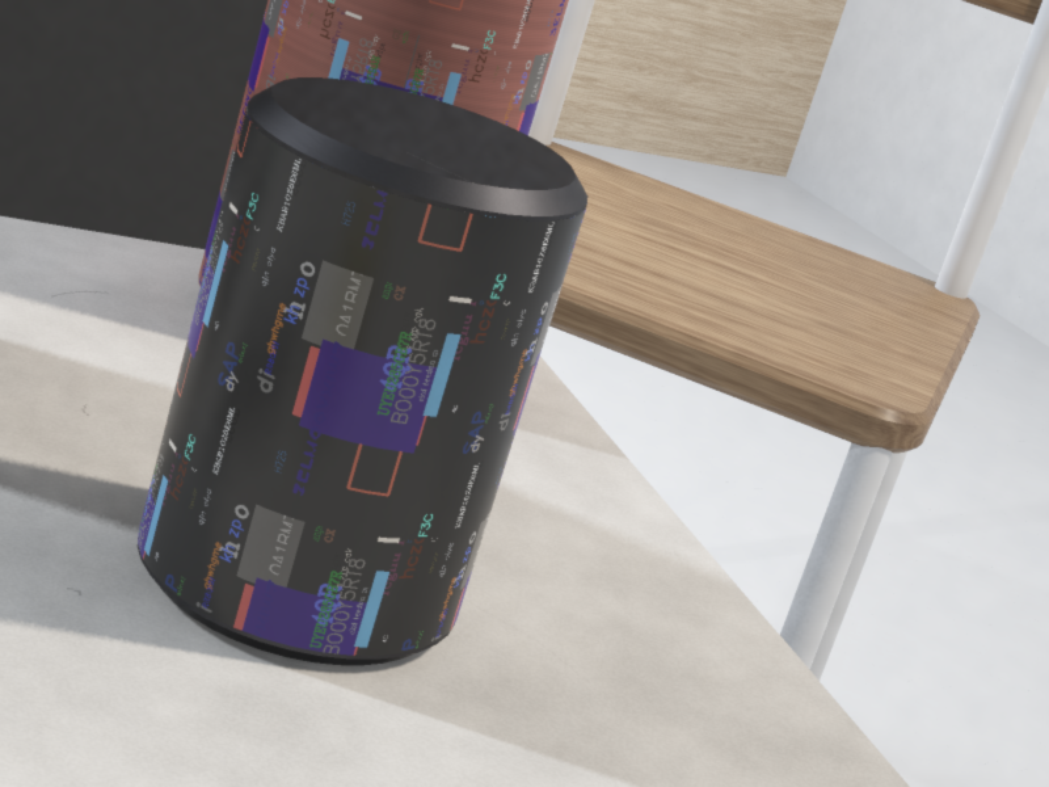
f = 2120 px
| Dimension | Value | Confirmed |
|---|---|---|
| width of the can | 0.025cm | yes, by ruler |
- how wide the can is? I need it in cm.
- It looks closer to 7.2cm, so I'd double-check that 0.025cm.
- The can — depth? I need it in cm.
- 42.3cm
